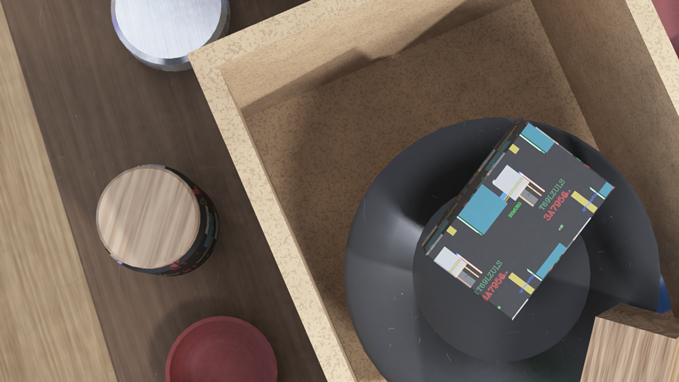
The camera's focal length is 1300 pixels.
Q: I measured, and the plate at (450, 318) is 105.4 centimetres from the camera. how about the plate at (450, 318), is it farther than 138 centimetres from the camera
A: no
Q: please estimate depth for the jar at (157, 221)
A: The camera is 101.6 centimetres from the jar at (157, 221).
